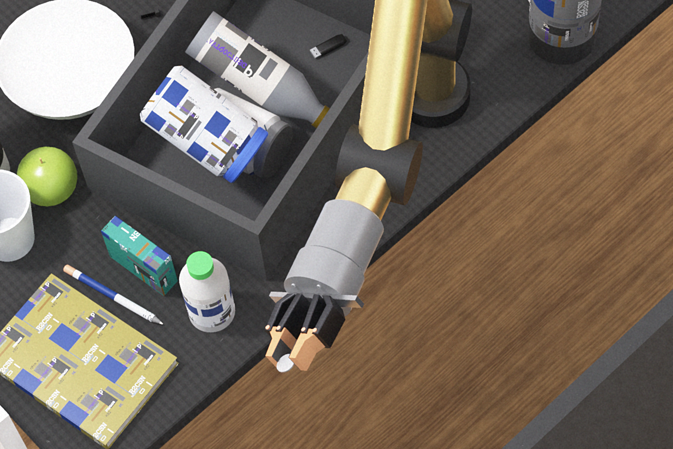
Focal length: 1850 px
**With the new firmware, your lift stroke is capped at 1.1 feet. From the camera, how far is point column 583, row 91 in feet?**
I'd estimate 10.4 feet.

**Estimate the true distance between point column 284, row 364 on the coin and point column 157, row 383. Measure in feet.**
Around 1.1 feet.

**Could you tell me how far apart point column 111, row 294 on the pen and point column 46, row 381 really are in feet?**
Somewhere around 0.4 feet.

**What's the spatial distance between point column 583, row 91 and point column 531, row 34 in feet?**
Around 2.7 feet.

